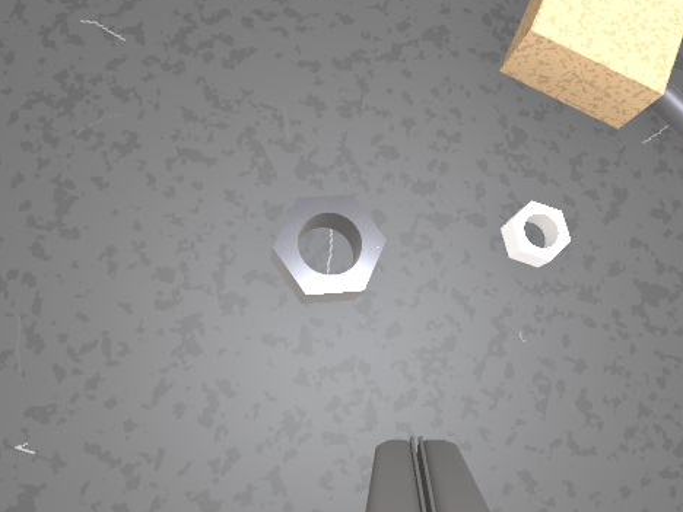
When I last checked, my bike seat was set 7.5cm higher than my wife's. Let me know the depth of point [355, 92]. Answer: about 23.7cm
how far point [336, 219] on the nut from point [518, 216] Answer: about 6.5cm
